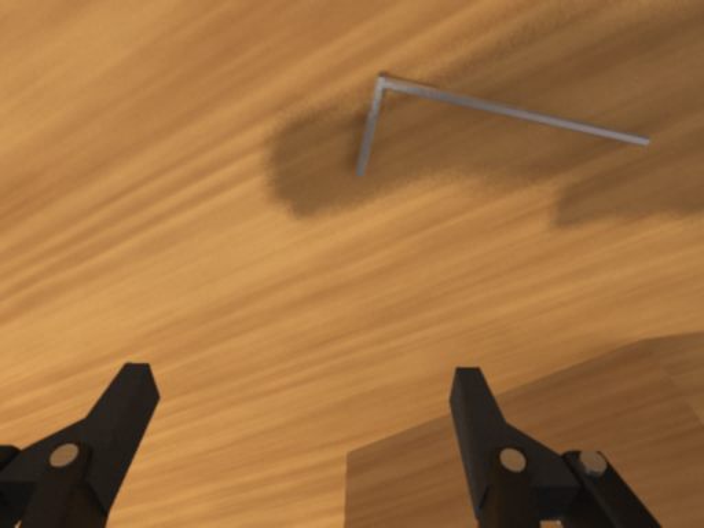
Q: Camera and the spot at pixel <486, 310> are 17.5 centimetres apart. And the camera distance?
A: 17.5 centimetres
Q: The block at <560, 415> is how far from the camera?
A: 17.9 centimetres
